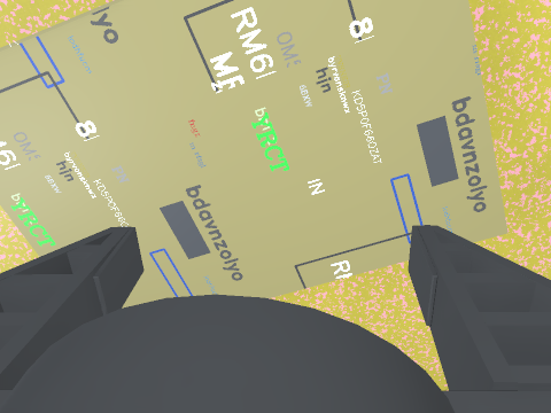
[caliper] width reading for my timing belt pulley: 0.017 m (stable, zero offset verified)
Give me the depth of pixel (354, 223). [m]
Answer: Around 0.165 m.
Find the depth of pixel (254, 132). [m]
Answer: Around 0.151 m.
